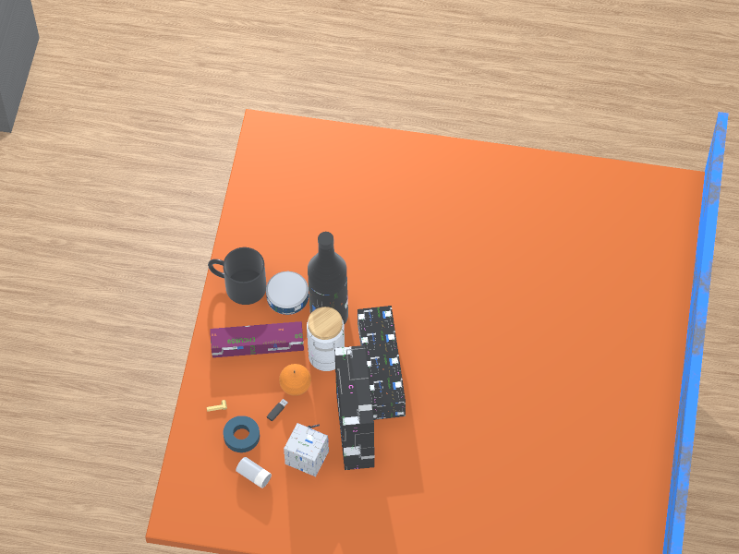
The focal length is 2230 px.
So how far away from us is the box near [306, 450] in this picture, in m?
The camera is 4.23 metres from the box near [306, 450].
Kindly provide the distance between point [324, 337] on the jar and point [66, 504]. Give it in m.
About 1.26 metres apart.
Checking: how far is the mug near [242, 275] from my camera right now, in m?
Estimated at 4.49 metres.
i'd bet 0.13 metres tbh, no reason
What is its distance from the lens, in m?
I'd estimate 4.49 metres.
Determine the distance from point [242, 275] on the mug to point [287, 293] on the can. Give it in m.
0.11 metres or so.
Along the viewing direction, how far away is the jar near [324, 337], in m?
It's about 4.27 metres away.
